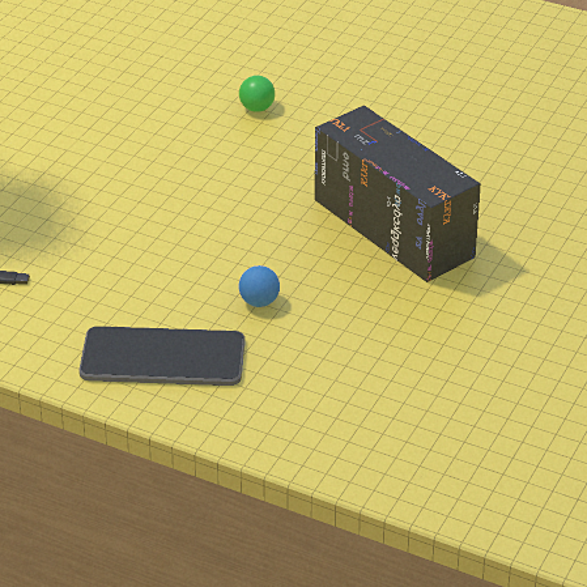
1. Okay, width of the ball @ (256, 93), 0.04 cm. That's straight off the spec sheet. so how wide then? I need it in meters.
About 0.04 m, going by the photo. Is 0.04 cm a typo?
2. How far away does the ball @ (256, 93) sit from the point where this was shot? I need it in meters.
Approx. 2.23 m
